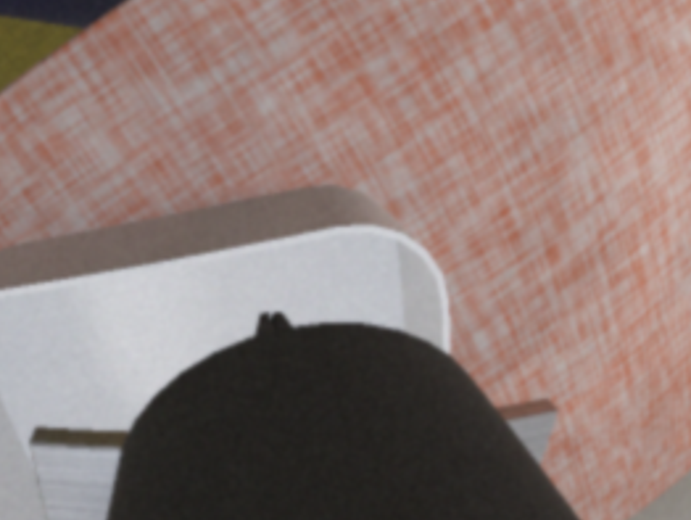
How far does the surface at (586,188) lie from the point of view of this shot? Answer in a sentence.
I'd estimate 32.6 cm.
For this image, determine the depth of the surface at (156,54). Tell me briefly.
24.4 cm from the camera.
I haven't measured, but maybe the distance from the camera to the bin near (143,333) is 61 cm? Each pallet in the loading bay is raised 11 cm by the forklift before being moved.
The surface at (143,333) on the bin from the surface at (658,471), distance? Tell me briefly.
Somewhere around 47.4 cm.
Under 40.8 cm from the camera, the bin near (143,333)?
yep
